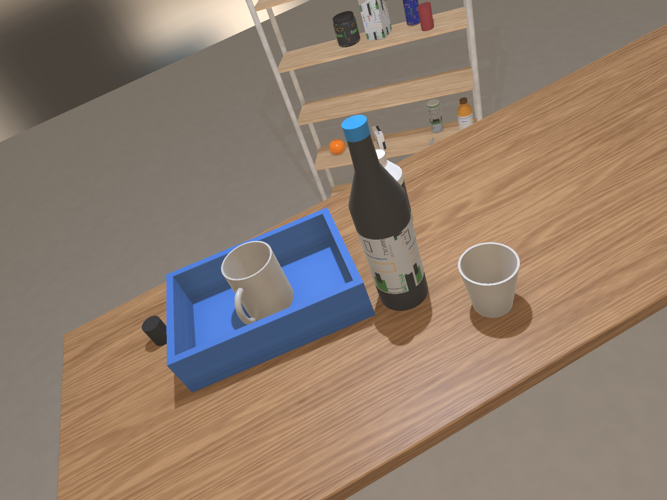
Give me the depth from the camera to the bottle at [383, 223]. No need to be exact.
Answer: 61 cm
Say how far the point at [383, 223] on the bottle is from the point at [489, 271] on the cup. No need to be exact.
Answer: 19 cm
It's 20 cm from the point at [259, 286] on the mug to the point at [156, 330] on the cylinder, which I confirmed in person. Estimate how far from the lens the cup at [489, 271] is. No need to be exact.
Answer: 67 cm
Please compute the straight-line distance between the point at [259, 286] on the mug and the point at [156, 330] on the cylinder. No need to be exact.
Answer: 20 cm
